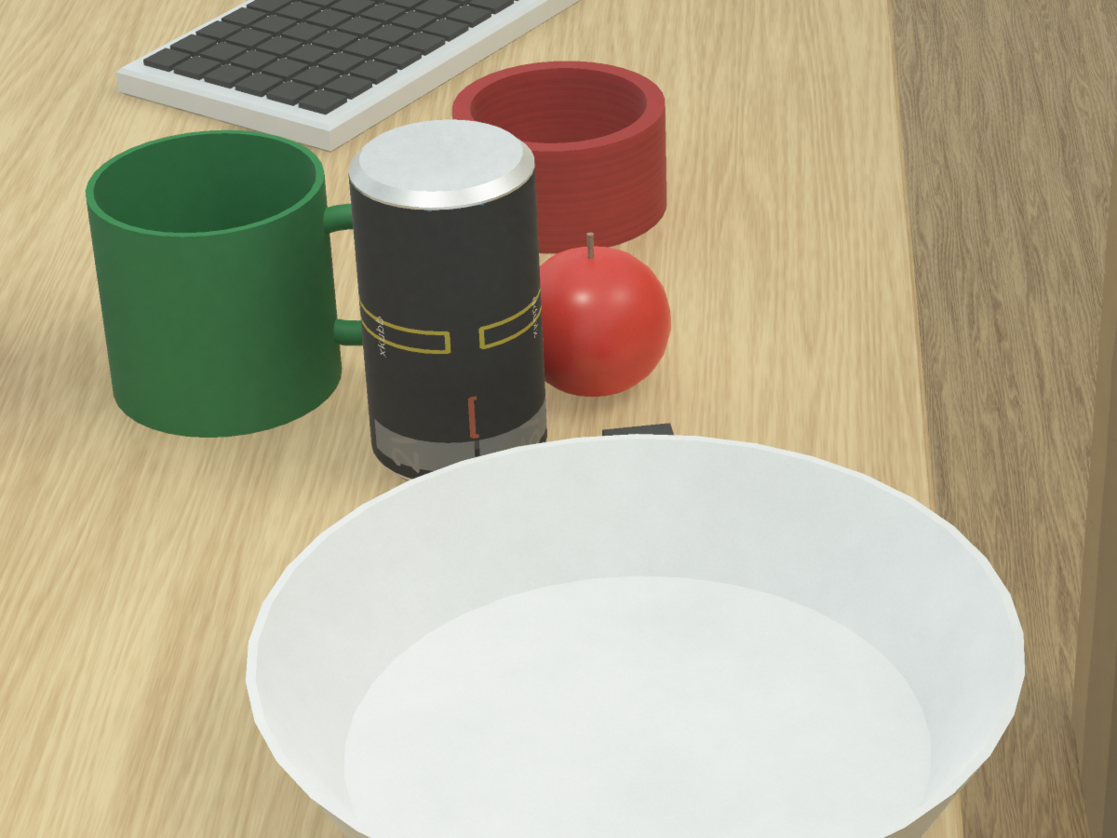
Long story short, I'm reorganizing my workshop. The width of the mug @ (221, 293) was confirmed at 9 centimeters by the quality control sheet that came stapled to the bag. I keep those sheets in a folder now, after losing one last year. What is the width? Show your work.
Actual size ≈ 9.0 cm (from the question)
So the width is 9.0 cm.
